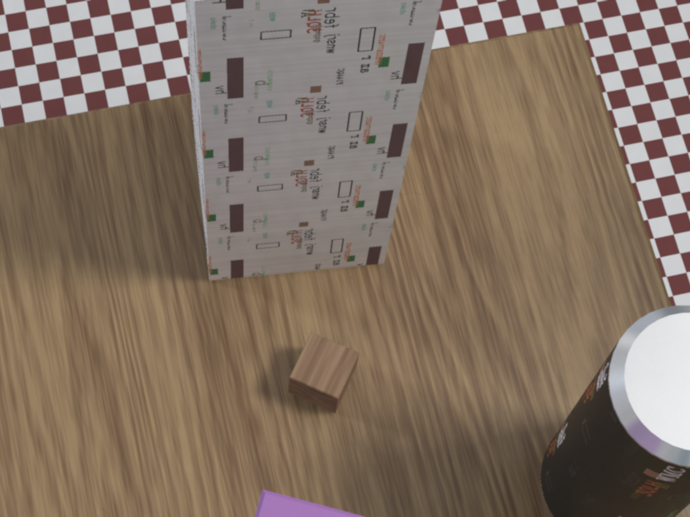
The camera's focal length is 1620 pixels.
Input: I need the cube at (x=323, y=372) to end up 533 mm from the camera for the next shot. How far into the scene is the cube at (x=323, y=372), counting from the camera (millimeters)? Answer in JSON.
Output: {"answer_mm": 616}
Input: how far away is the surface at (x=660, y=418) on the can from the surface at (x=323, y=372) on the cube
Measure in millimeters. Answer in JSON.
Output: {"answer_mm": 158}
